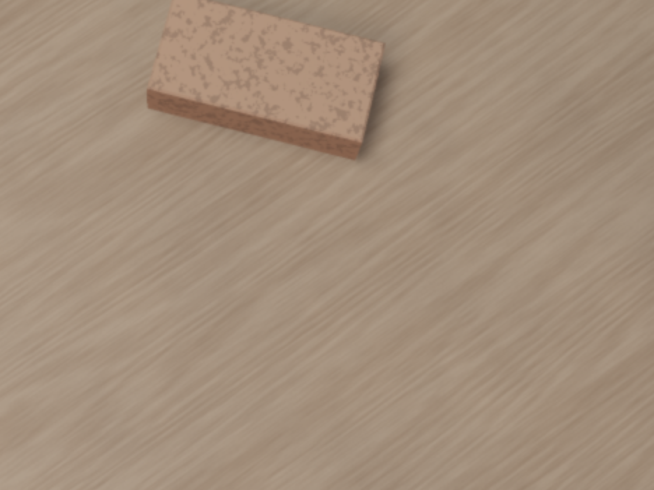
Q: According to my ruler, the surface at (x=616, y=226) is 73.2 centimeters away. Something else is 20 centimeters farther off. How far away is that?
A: It works out to 93.2 centimeters.
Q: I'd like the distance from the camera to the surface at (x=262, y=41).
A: The scene depth at the surface at (x=262, y=41) is 70.7 centimeters.
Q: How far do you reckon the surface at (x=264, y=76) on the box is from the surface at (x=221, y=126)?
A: The Euclidean distance from the surface at (x=264, y=76) on the box to the surface at (x=221, y=126) measures 3.4 centimeters.
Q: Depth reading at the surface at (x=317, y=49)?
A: The range from the camera to the surface at (x=317, y=49) is 70.8 centimeters.
